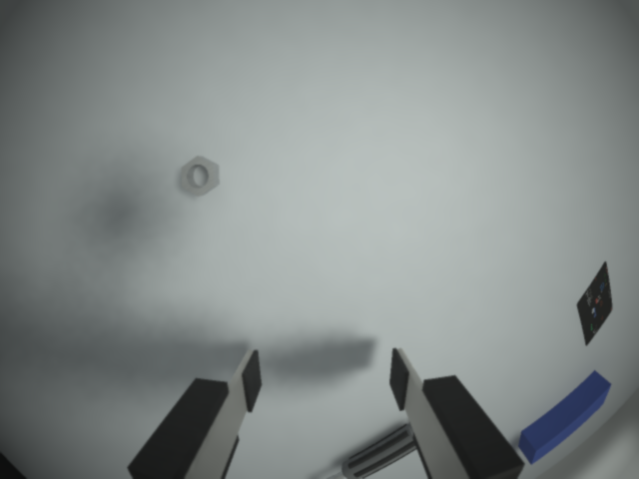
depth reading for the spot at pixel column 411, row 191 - 13.1 centimeters
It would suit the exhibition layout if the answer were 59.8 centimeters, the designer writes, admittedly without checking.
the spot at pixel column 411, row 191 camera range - 13.1 centimeters
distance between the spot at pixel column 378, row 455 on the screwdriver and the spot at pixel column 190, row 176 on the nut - 22.2 centimeters
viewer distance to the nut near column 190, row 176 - 11.8 centimeters
